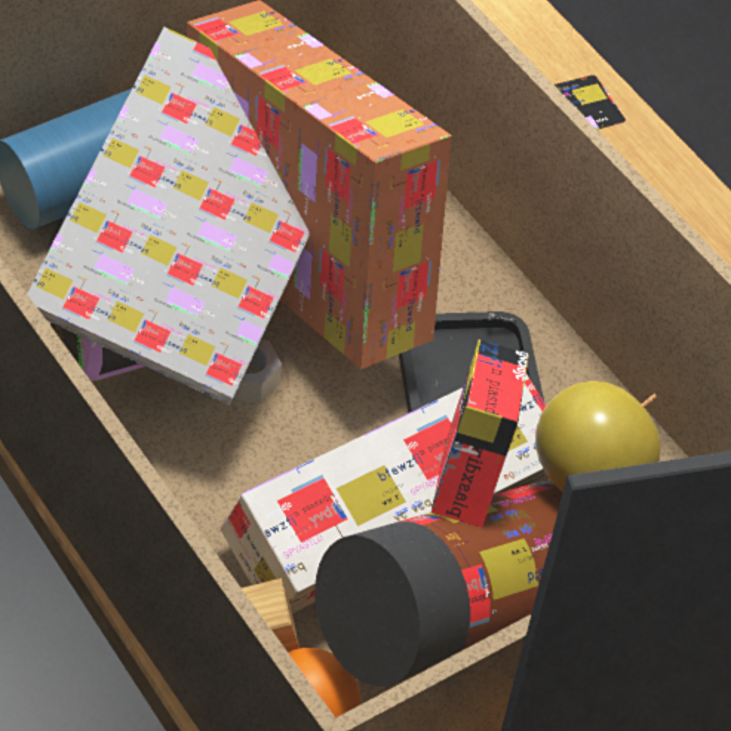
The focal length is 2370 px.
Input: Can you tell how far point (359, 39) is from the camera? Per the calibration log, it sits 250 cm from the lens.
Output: 250 cm
